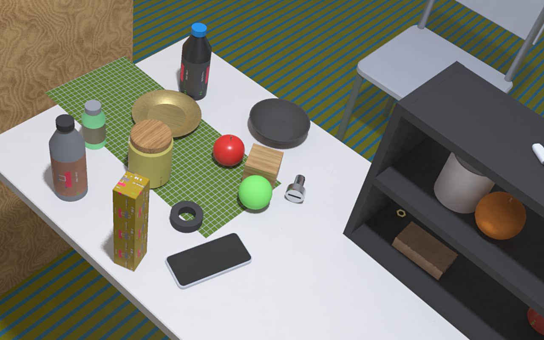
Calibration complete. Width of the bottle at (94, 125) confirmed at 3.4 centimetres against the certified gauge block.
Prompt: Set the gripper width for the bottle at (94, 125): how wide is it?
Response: 3.4 centimetres.

